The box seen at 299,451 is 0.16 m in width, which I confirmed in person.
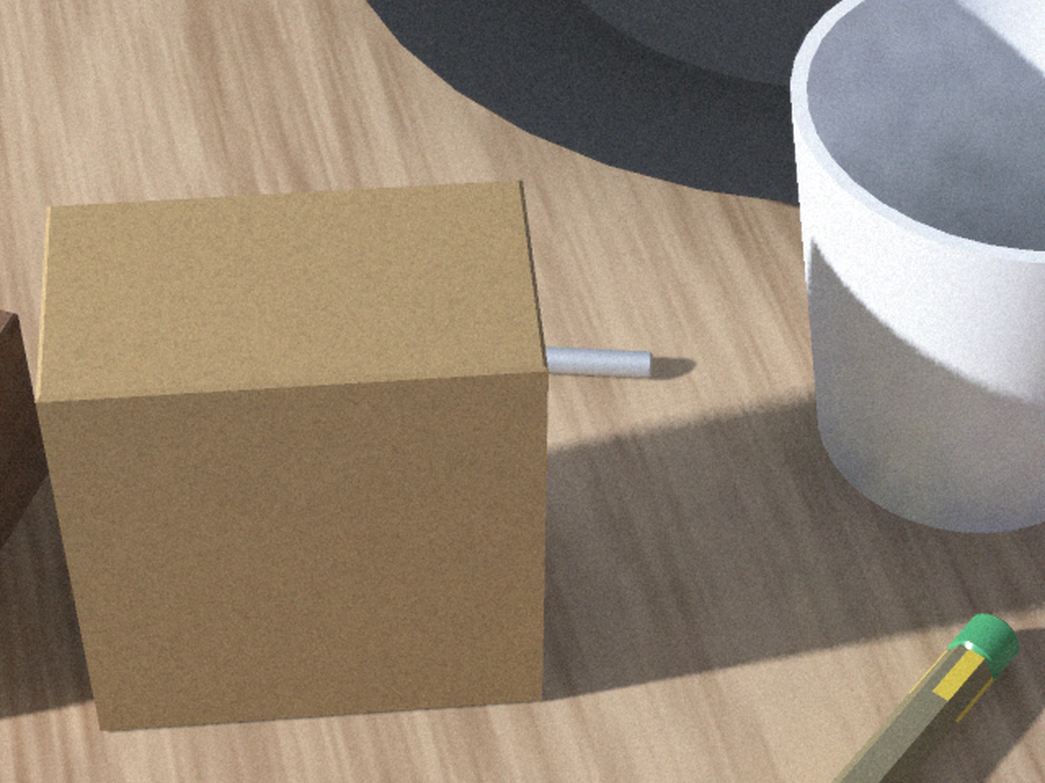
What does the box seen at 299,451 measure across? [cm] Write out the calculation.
Actual size ≈ 16.0 cm (given)
There's nothing to calculate: the width is 16.0 cm.
